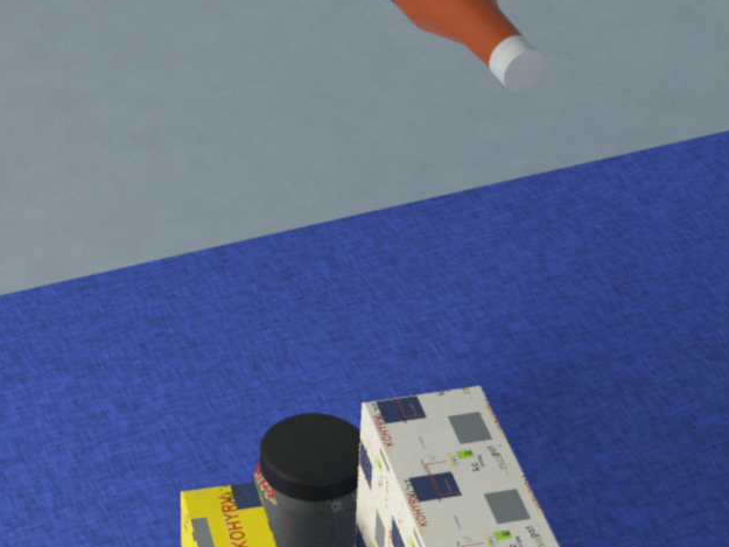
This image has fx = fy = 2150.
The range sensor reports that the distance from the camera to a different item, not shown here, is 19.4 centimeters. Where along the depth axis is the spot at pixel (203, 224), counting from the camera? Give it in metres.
~2.913 m

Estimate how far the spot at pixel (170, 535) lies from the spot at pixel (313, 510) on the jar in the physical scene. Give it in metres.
~0.14 m

